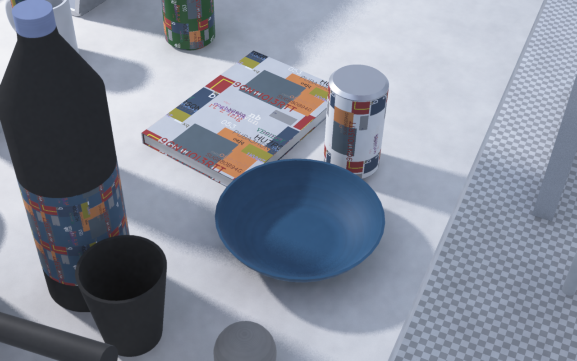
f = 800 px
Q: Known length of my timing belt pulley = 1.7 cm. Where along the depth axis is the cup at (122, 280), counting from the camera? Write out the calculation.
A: True span ≈ 11.0 cm
Endpoints: (106, 238), (156, 344)
Span in pixels = √((156 - 106)² + (344 - 238)²) = 117 px
Distance from the camera = focal length · true span / span in pixels = 800 · 11.0 / 117 = 75.2 cm
